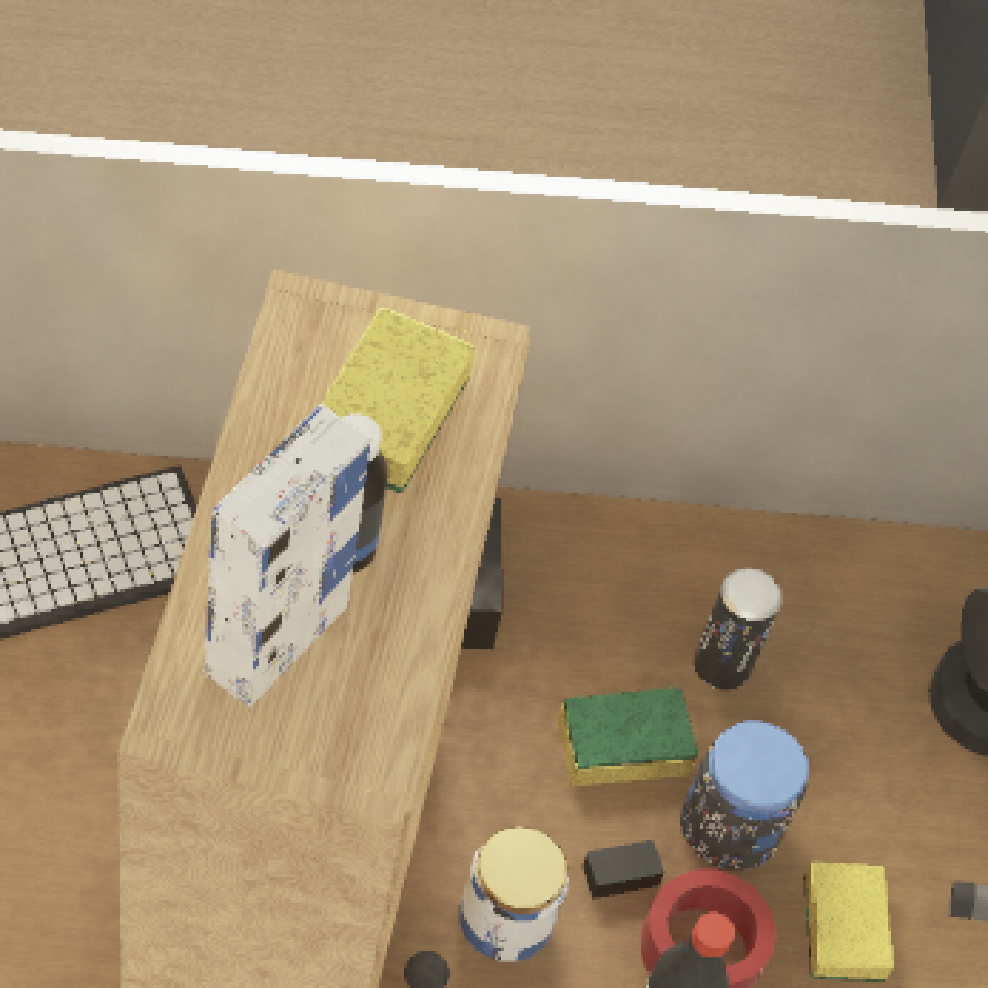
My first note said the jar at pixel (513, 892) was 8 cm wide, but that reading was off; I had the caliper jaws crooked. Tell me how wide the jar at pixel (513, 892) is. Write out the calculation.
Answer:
Distance from the camera ≈ 207.3 cm
Edges: (467, 880), (560, 906)
Size in the image = √((560 - 467)² + (906 - 880)²) = 97 px
Focal length ≈ 2490 px
Actual size = distance from the camera · size in the image / focal length = 207.3 · 97 / 2490 = 8.1 cm
